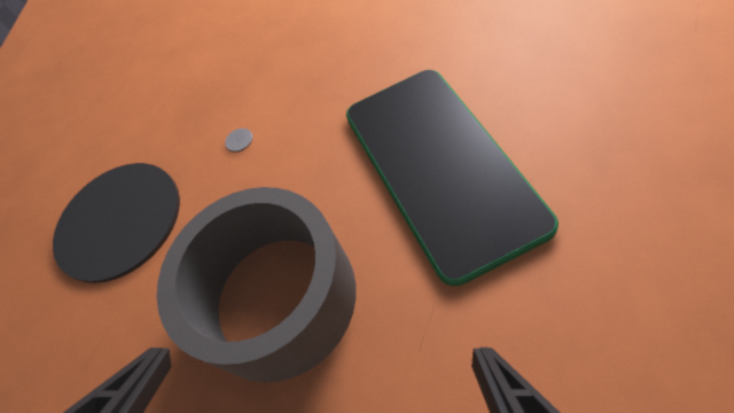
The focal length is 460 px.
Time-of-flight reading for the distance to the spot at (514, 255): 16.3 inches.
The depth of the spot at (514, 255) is 16.3 inches.
